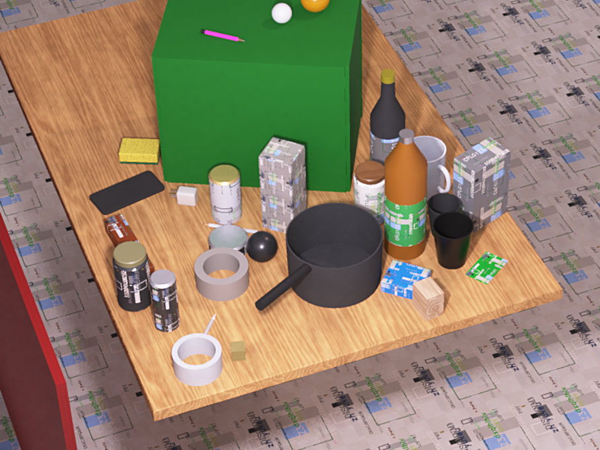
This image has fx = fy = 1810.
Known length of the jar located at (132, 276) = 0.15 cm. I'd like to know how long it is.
Roughly 0.15 m. The 0.15 cm figure must have the wrong number or unit.
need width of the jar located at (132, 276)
Approx. 0.07 m.
